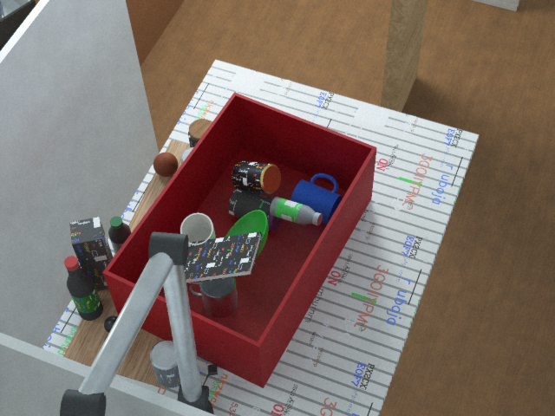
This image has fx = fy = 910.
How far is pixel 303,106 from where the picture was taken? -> ~2.58 m
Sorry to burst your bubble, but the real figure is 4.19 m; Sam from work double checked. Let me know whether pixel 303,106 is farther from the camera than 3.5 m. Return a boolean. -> true
